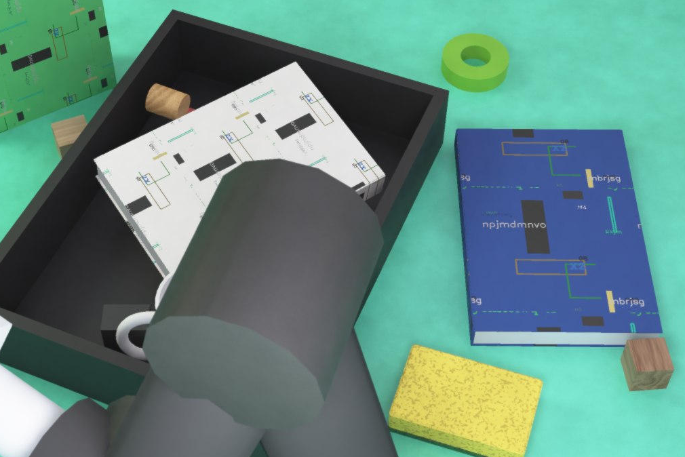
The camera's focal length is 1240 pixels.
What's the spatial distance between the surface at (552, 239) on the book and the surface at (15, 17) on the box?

Estimated: 54.5 cm.

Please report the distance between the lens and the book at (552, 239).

Close to 115.3 cm.

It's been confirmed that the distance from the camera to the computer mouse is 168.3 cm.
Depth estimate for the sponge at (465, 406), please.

The depth is 103.6 cm.

